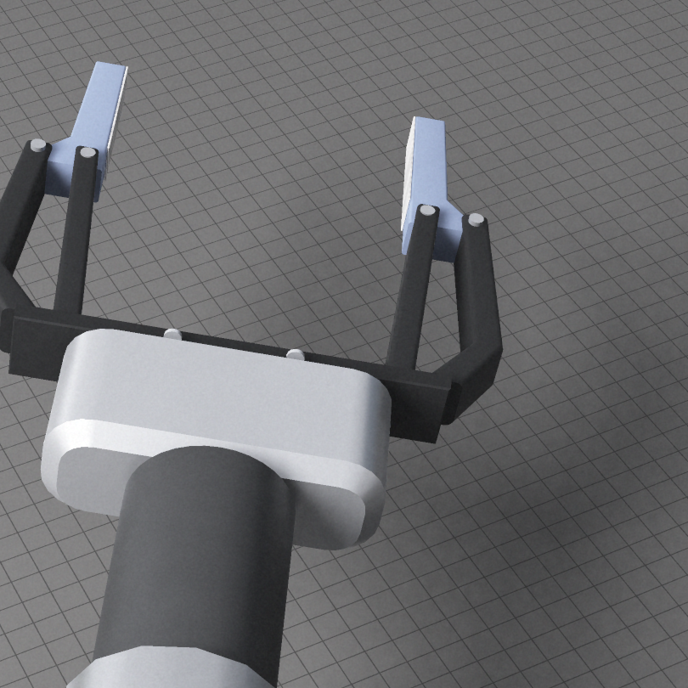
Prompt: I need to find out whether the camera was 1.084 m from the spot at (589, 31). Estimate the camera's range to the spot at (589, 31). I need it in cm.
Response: 91.4 centimetres

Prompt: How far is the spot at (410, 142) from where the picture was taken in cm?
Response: 70.2 centimetres

